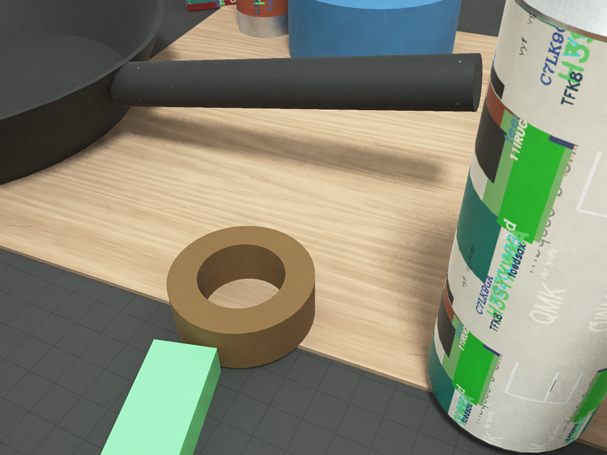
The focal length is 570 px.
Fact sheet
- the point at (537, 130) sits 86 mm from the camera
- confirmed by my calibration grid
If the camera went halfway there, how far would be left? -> 43 mm
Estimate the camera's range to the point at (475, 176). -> 105 mm
